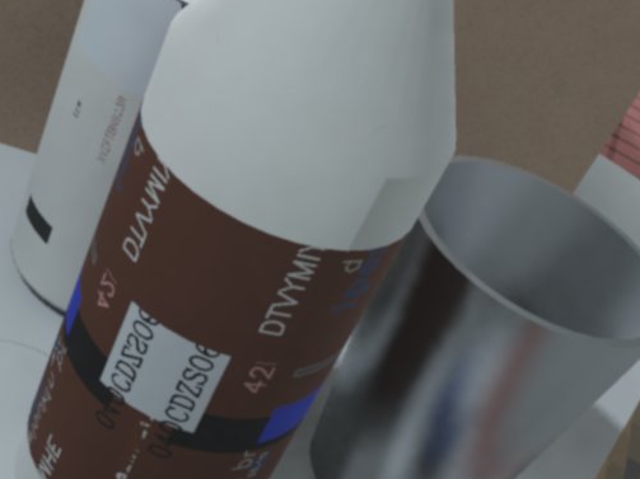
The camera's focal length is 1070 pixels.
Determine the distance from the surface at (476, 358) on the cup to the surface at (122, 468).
My estimate is 9.2 centimeters.
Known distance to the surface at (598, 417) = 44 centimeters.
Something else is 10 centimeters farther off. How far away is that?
That would be 54 centimeters.
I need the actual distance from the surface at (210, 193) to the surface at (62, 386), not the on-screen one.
I get 8 centimeters.
